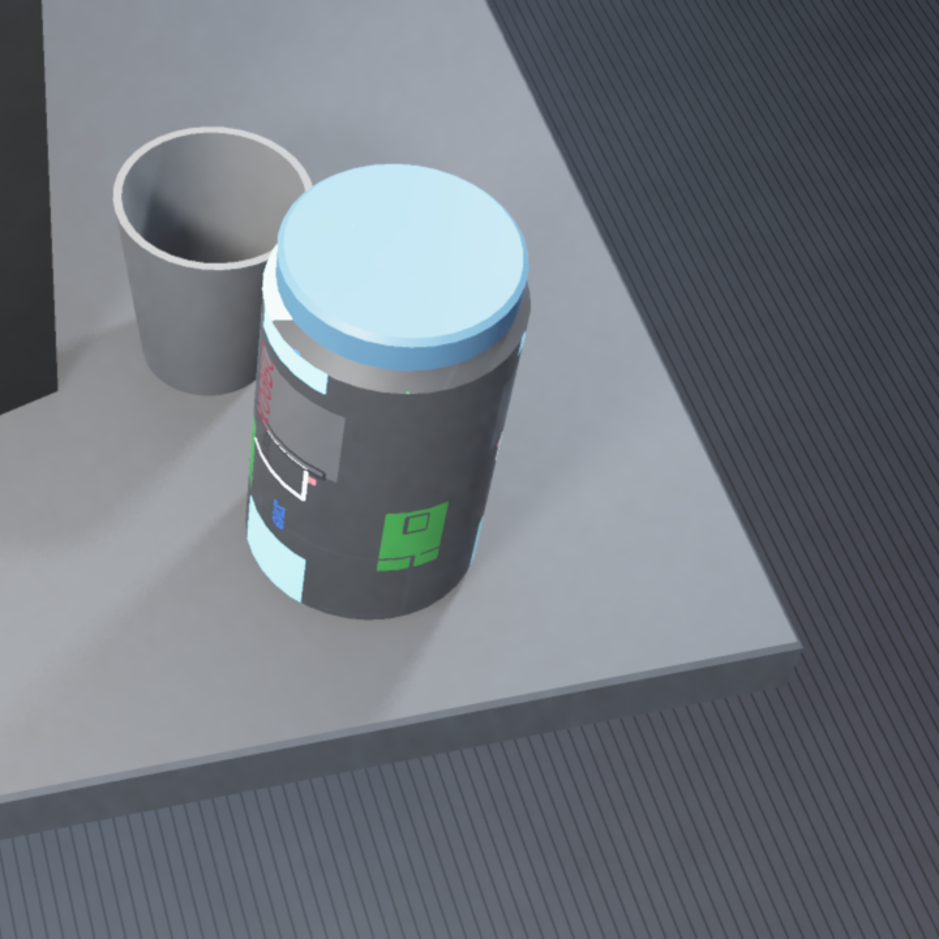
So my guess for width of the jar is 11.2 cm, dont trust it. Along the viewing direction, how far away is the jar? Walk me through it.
Real span ≈ 8.3 cm
Edges: (257, 363), (505, 420)
Span in the image = √((505 - 257)² + (420 - 363)²) = 254 px
Focal length ≈ 2050 px
Distance from the camera = focal length · real span / span in the image = 2050 · 8.3 / 254 = 67.0 cm
